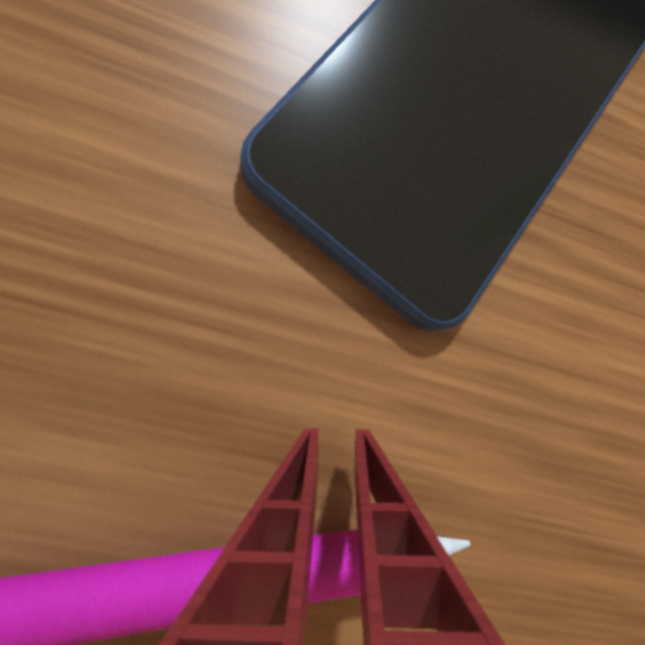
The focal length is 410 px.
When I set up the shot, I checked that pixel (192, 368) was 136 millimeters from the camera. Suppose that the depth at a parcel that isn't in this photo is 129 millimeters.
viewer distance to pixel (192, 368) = 136 millimeters
